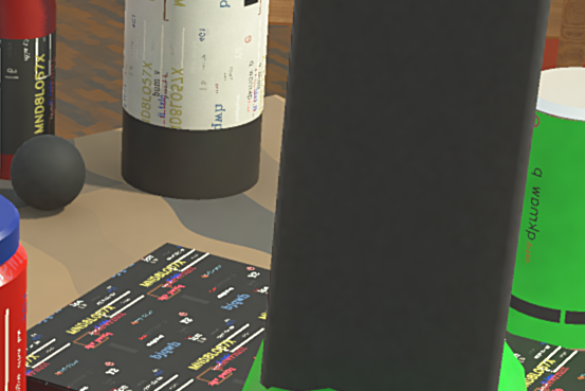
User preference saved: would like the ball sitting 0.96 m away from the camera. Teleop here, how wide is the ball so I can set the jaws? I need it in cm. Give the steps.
Depth ≈ 130.6 cm
Endpoints: (11, 172), (85, 172)
Size in pixels = 85 - 11 = 74 px
Focal length ≈ 2510 px
Physical size = depth × size in pixels / focal length = 130.6 × 74 / 2510 = 3.9 cm
